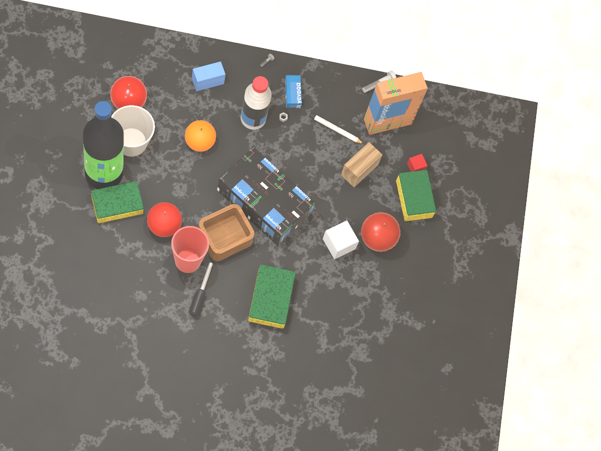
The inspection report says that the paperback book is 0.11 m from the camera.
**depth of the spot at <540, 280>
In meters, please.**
Close to 3.73 m.

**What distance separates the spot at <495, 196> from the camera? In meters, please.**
About 3.1 m from the camera.

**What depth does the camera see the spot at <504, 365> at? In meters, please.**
Roughly 2.98 m.

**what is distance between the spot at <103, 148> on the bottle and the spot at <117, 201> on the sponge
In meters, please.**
It's about 0.17 m.

